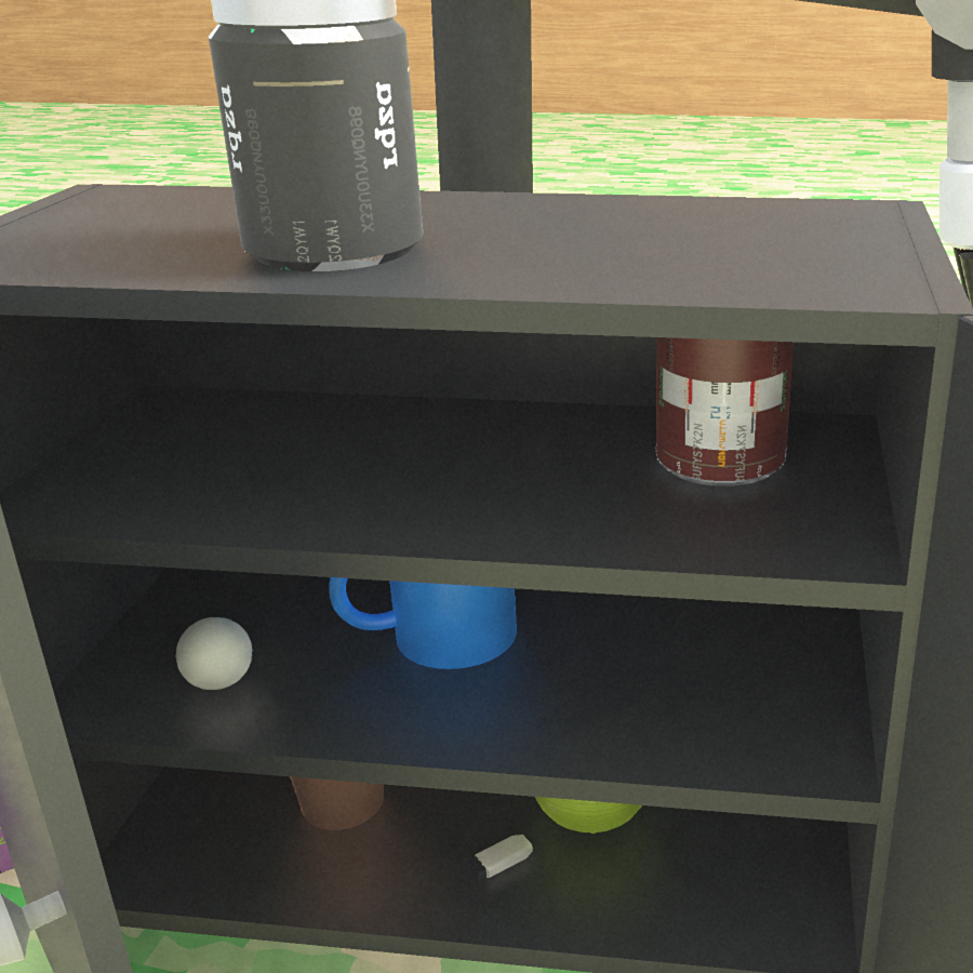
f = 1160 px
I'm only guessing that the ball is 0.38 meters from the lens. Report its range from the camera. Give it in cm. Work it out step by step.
Real span: about 4.1 cm
Edges: (176, 653), (251, 653)
Apparent span = 251 - 176 = 75 px
Distance from the camera = focal length * real span / apparent span = 1160 * 4.1 / 75 = 63.4 cm
